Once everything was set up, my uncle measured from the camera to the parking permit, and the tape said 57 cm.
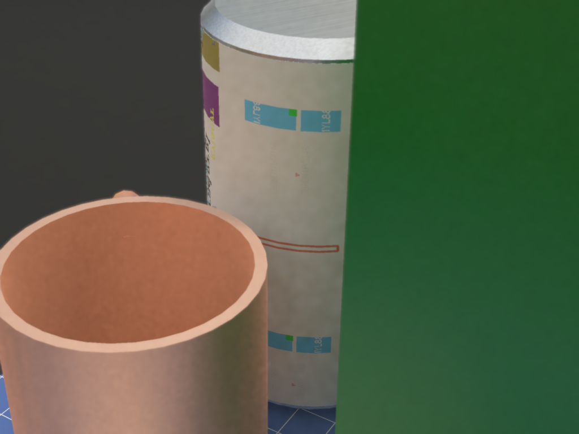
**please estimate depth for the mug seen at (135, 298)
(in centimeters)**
27 cm, roughly.

